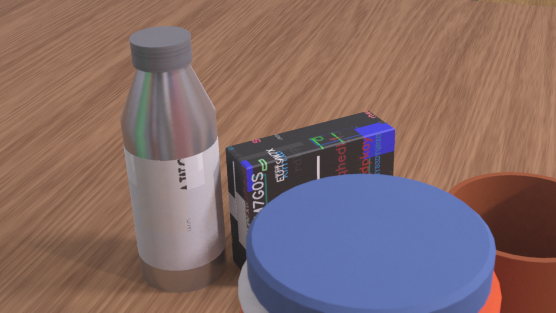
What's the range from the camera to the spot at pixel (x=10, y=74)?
719 millimetres
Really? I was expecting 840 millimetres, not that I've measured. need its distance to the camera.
719 millimetres
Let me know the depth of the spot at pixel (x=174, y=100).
391 millimetres
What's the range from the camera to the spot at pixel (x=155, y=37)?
392 millimetres
